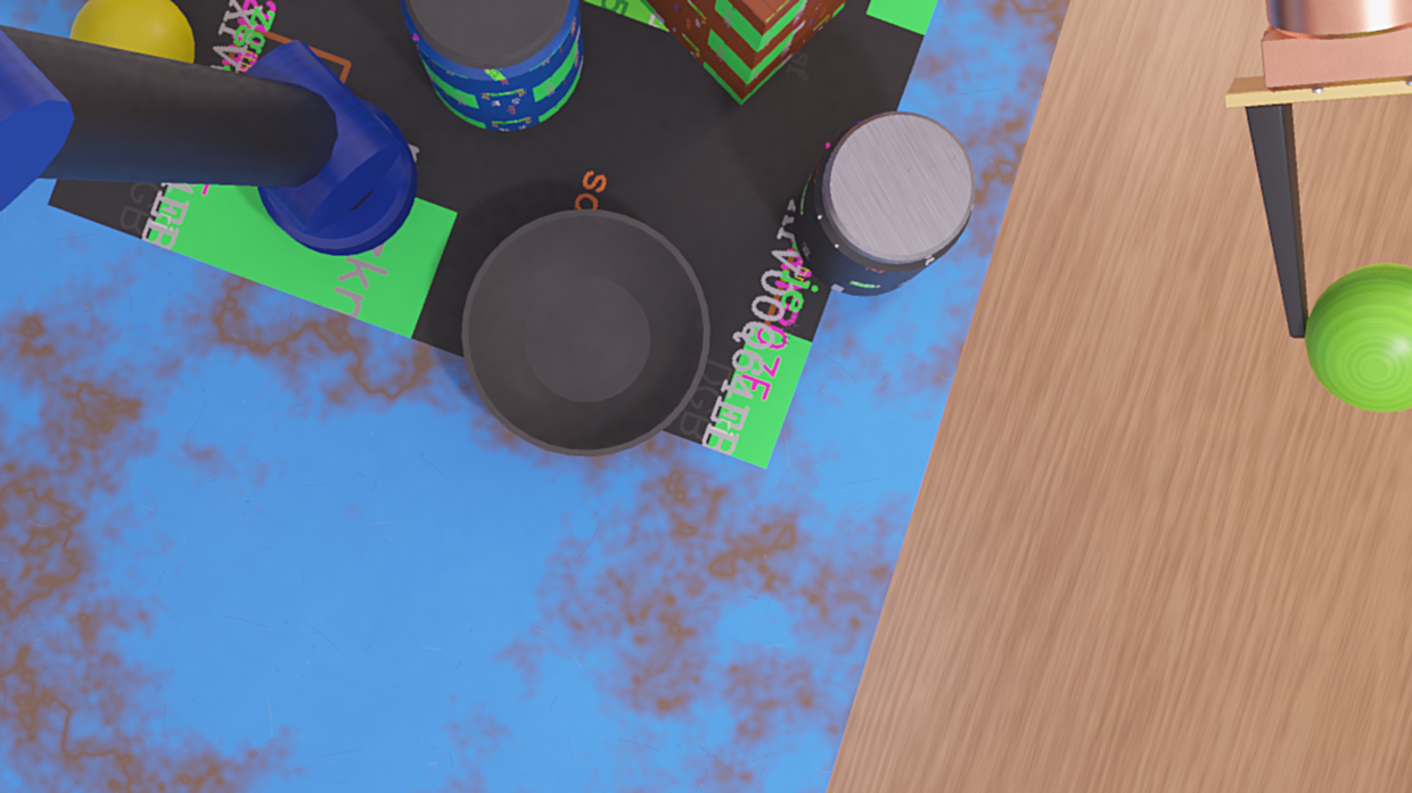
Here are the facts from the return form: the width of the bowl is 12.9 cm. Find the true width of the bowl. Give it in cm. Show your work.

True size: about 12.9 cm (your figure)
So the width is 12.9 cm.
